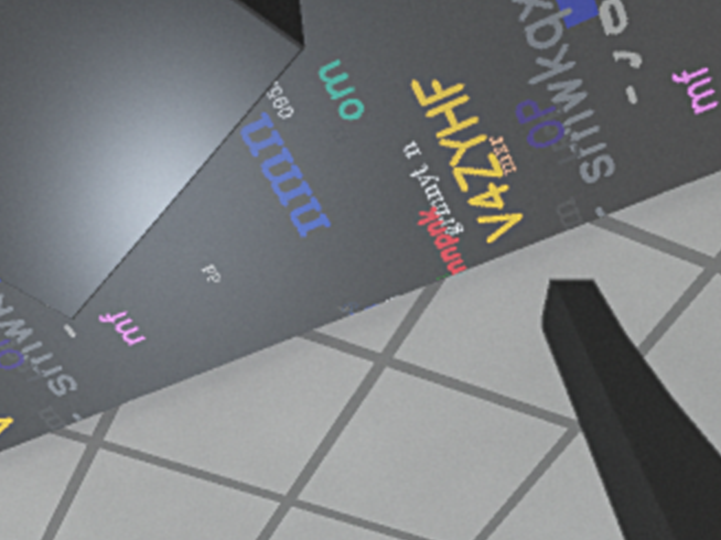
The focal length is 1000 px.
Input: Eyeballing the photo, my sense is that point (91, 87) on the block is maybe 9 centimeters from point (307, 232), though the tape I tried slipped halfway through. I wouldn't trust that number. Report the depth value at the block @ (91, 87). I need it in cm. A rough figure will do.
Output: 16 centimeters
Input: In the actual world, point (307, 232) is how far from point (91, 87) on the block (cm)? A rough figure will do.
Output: 7 centimeters
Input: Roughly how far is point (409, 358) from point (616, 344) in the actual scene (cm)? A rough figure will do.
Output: 14 centimeters
